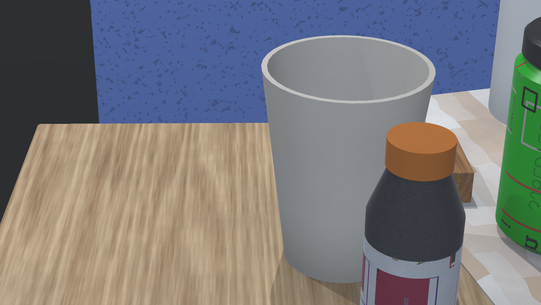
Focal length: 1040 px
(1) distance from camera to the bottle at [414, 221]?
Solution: Its depth is about 442 mm.
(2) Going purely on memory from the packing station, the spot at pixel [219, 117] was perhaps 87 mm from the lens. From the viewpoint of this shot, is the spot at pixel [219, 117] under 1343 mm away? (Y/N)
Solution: Y
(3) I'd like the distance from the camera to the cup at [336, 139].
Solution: 507 mm from the camera.
